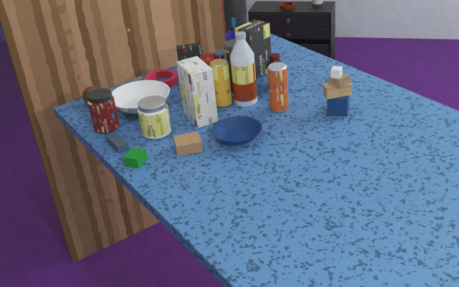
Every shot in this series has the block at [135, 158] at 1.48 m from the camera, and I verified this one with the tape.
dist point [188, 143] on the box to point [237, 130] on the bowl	0.16 m
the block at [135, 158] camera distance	1.48 m
